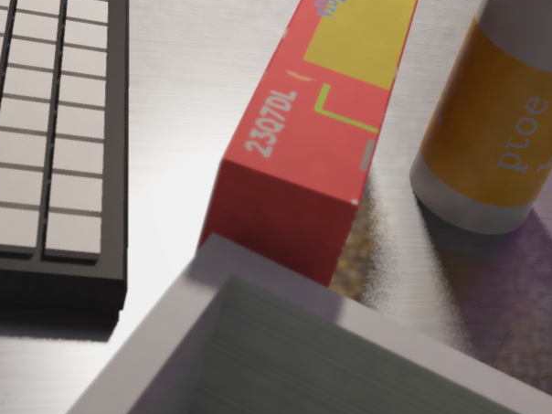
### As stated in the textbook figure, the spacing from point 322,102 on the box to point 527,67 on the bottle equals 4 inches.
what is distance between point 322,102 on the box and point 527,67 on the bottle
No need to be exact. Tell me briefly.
I get 4 inches.

